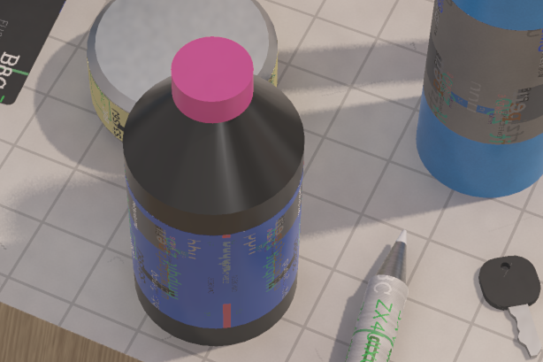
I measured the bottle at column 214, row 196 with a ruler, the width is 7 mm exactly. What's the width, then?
About 7 centimeters, going by the photo. Is 7 mm a typo?
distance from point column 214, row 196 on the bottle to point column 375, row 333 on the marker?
Approx. 11 centimeters
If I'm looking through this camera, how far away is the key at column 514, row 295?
Approx. 77 centimeters
